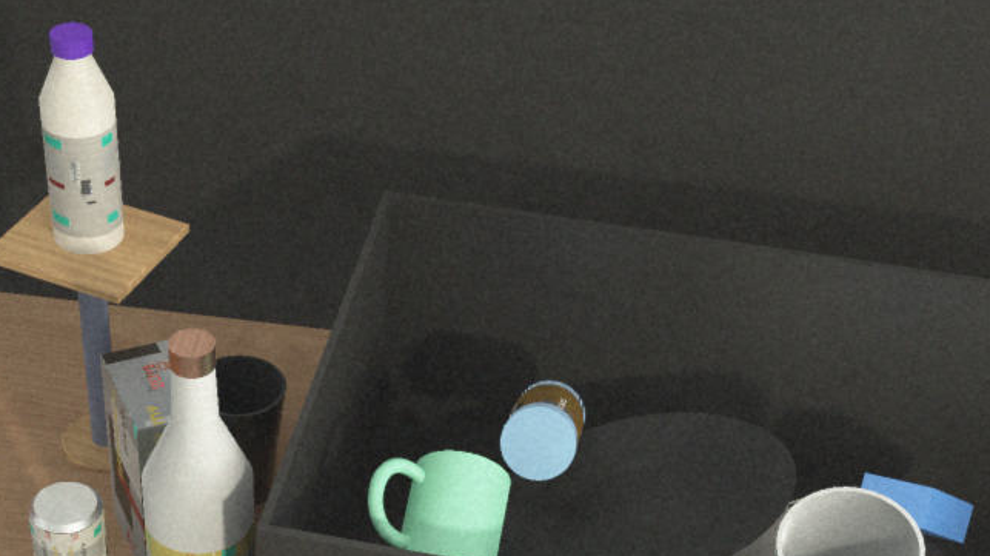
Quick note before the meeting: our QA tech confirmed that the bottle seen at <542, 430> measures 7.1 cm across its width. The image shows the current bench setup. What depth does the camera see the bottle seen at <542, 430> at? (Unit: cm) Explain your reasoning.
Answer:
Physical size = 7.1 cm (from the question)
Edge pixels: (508, 418), (578, 442)
Size in the image = √((578 - 508)² + (442 - 418)²) = 74 px
Focal length ≈ 1690 px
Depth = focal length · physical size / size in the image = 1690 · 7.1 / 74 = 162.1 cm
